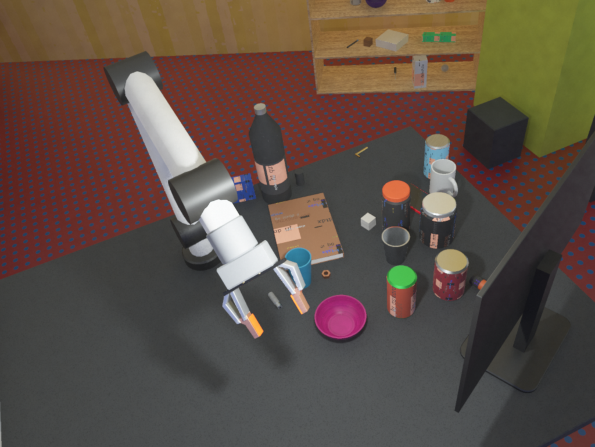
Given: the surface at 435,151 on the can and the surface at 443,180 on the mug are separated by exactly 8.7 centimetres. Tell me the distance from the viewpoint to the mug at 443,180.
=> around 148.1 centimetres
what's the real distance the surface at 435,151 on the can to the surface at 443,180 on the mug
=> 8.7 centimetres
